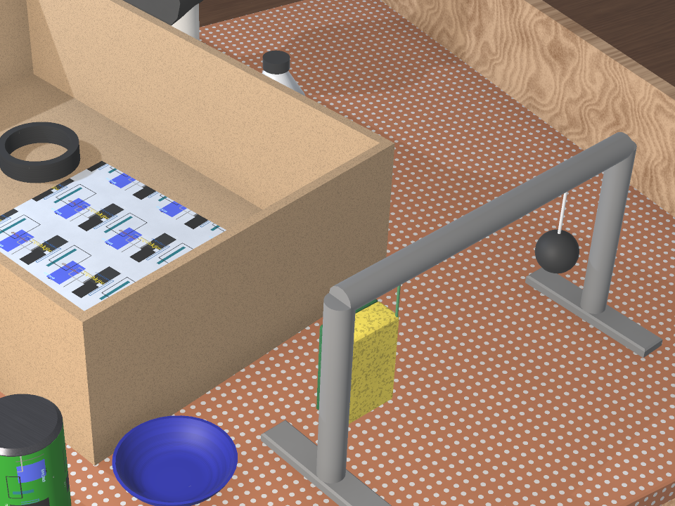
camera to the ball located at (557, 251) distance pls Around 1.4 metres.
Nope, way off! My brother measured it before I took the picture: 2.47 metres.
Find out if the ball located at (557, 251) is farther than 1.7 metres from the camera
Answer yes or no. yes
